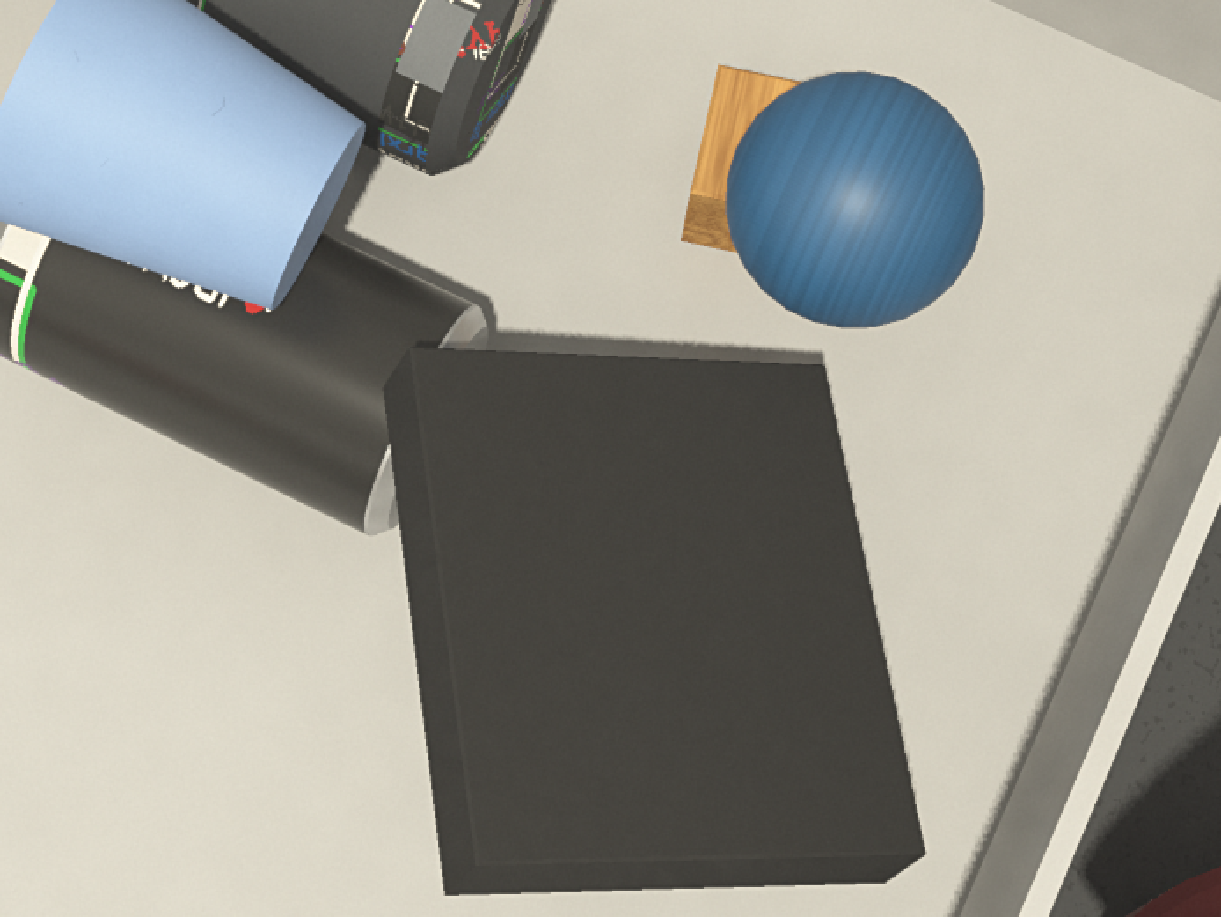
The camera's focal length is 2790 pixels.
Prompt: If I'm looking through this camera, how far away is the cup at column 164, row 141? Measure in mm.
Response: Somewhere near 656 millimeters.

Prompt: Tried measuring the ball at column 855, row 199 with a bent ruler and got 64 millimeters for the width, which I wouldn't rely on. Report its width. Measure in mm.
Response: Looks like 63 millimeters.

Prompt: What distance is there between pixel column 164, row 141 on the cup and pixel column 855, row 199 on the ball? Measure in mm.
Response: approx 167 millimeters

